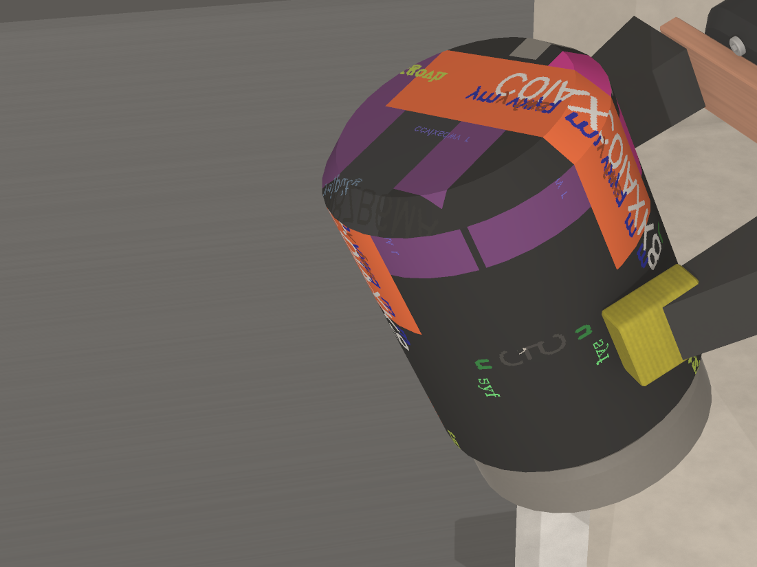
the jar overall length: 11.3cm
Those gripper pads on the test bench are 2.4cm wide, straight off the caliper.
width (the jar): 6.5cm
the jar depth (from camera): 32.8cm
